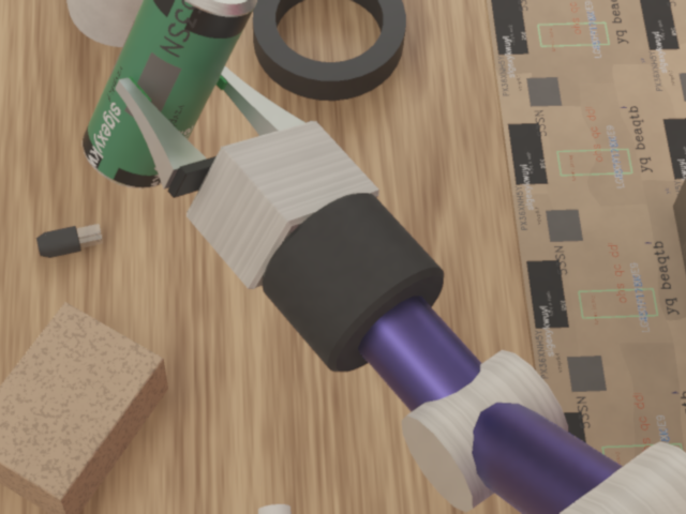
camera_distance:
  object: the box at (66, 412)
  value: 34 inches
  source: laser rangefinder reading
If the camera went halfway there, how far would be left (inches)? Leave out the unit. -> 17
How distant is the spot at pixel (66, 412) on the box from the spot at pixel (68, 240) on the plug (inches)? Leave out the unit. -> 5.3
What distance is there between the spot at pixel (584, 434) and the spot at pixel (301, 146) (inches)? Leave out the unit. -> 37.3
